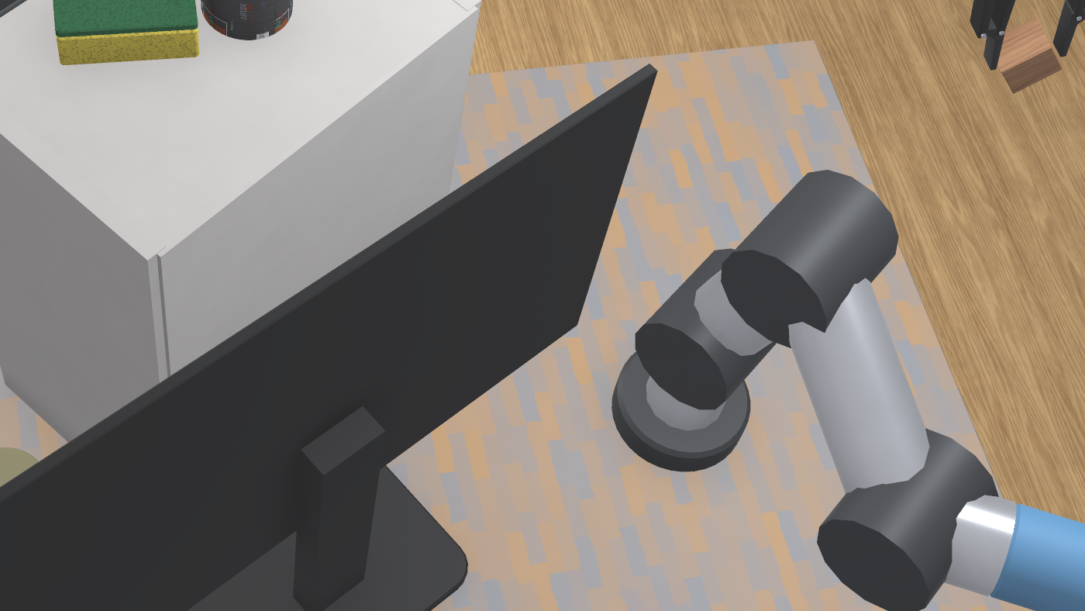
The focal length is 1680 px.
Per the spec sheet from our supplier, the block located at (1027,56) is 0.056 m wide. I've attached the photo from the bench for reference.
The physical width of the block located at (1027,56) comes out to 0.056 m.
